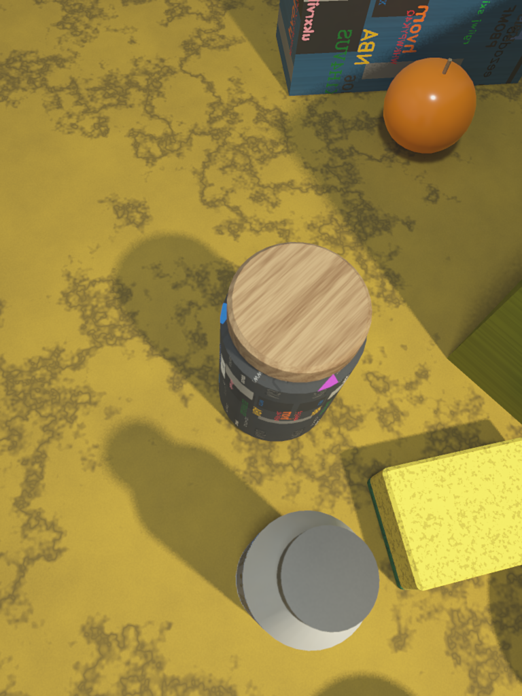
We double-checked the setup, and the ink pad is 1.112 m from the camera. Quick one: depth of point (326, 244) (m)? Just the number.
0.376

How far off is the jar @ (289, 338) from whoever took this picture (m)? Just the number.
0.223

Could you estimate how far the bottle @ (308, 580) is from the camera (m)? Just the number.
0.171

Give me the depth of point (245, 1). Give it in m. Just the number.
0.456

